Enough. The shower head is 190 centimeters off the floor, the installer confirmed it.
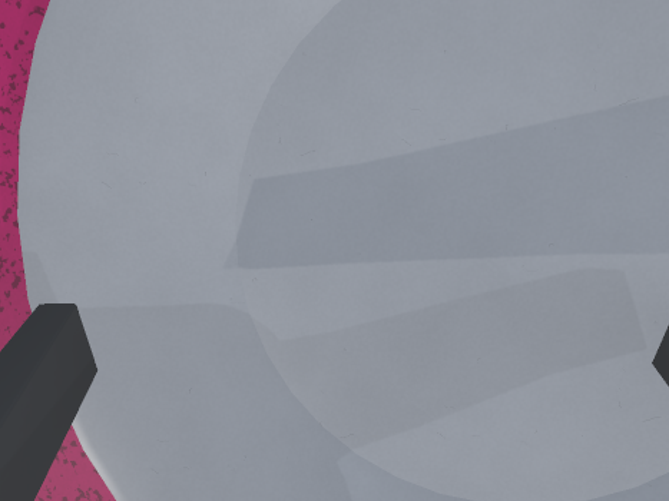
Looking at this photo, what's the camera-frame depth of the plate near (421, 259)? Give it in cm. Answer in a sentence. That's 11.9 cm.
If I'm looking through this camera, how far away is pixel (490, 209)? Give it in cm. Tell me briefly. Roughly 11.6 cm from the viewpoint.
